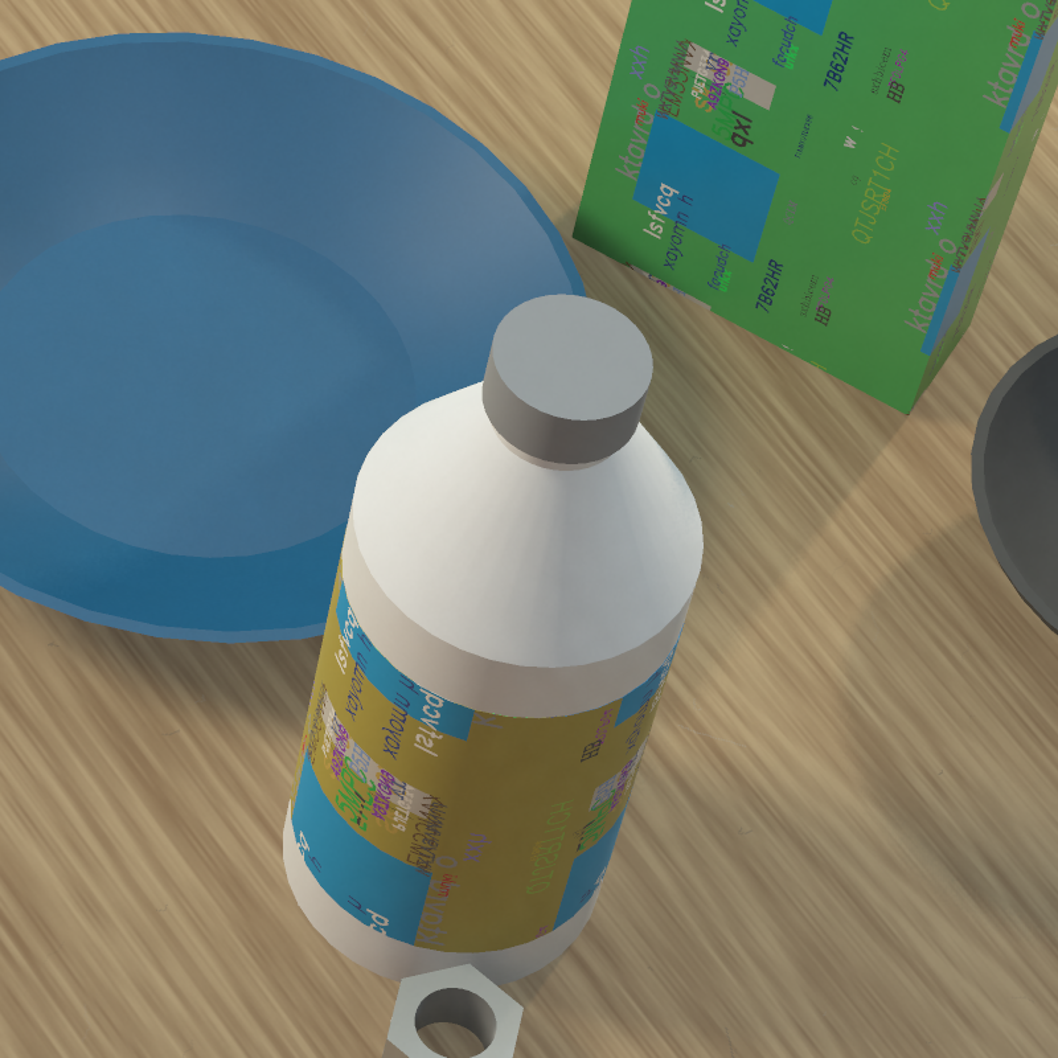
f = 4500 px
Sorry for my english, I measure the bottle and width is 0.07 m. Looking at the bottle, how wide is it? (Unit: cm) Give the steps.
Actual size = 7.0 cm (given)
So the width is 7.0 cm.
